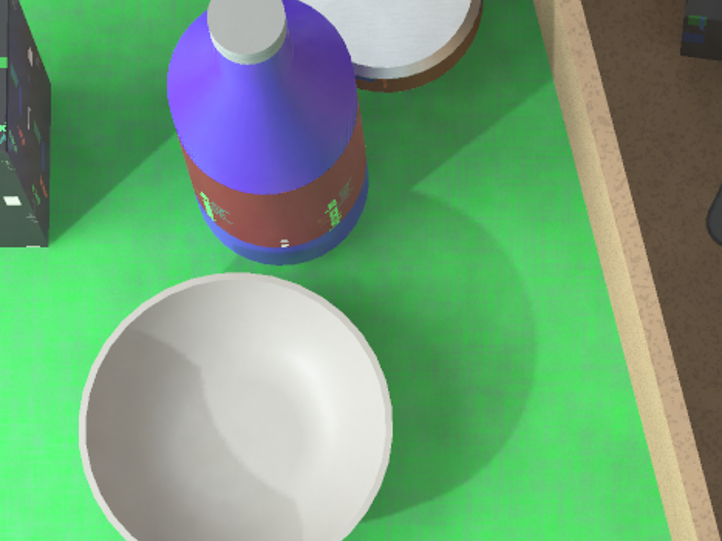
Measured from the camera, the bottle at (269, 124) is 221 cm away.
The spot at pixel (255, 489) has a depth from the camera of 240 cm.
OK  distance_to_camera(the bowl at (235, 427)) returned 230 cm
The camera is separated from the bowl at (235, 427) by 230 cm.
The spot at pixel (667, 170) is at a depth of 232 cm.
